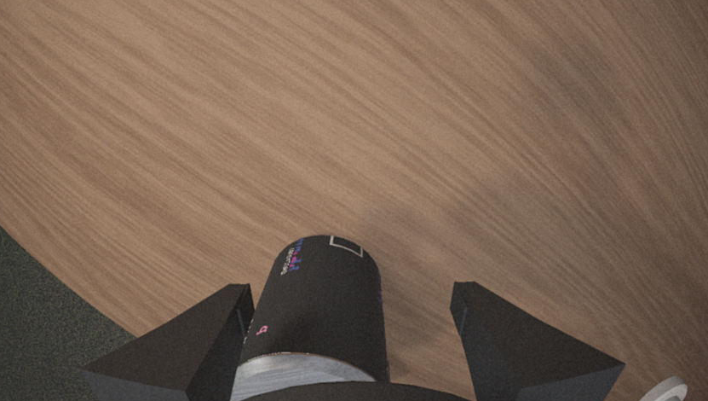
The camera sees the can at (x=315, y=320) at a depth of 148 millimeters.
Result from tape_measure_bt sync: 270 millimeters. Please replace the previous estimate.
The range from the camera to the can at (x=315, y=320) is 270 millimeters.
